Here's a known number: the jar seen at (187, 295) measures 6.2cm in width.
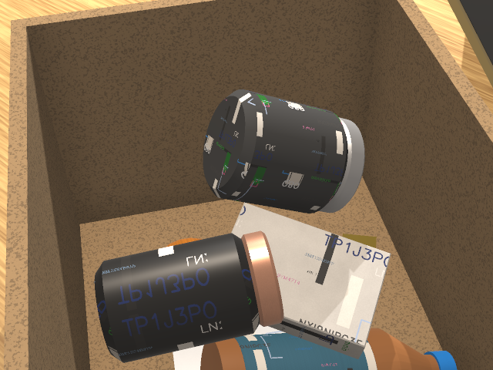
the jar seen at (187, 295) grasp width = 6.2cm
